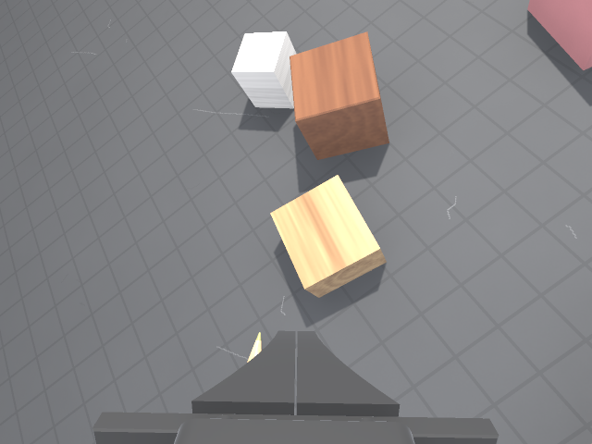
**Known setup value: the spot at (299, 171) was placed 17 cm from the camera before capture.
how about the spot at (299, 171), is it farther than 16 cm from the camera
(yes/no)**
Yes.

